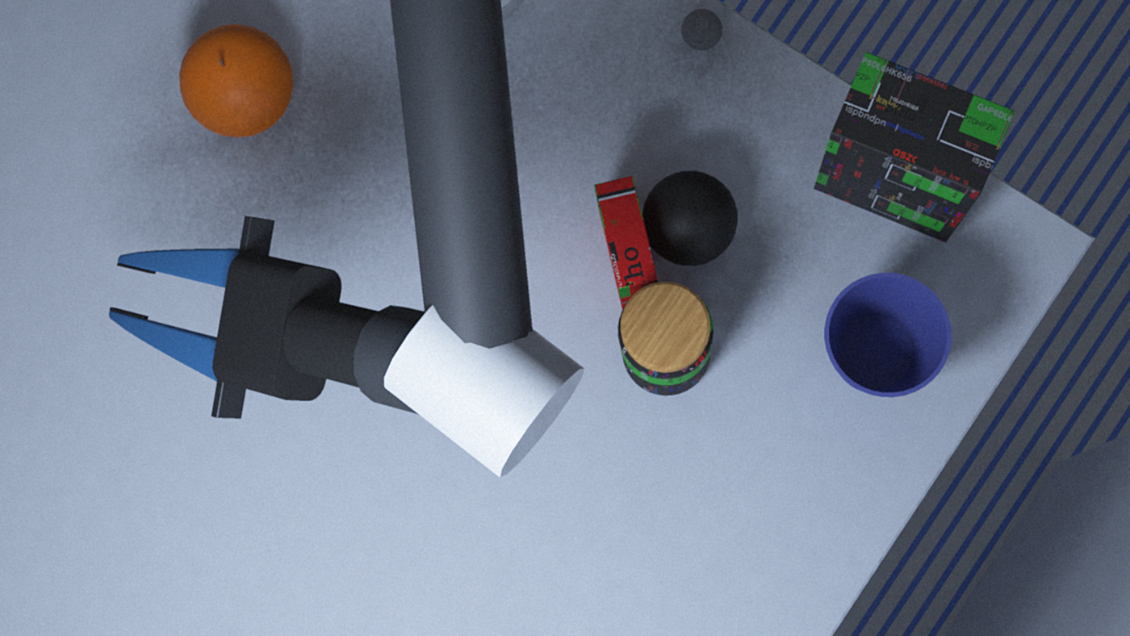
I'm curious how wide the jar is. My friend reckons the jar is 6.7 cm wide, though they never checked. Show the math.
Distance from the camera ≈ 113.8 cm
Opposite edges: (618, 338), (712, 338)
Size in the image = 712 − 618 = 94 px
Focal length ≈ 1780 px
True size = distance from the camera × size in the image / focal length = 113.8 × 94 / 1780 = 6.0 cm
